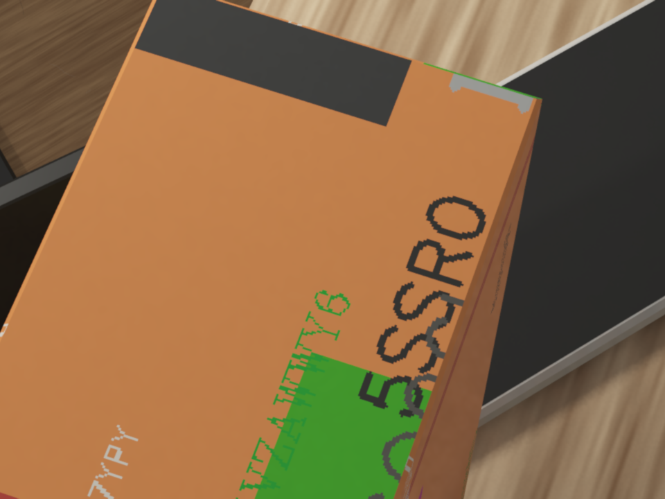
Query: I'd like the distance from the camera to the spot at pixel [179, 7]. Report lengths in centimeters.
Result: 38.4 centimeters
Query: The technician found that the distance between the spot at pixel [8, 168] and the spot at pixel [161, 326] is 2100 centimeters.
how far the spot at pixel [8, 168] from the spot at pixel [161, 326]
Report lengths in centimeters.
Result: That 2100 centimeters doesn't fit this picture. I'd estimate 71.1 centimeters.
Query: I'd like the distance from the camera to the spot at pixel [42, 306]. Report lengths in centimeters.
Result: 35.9 centimeters
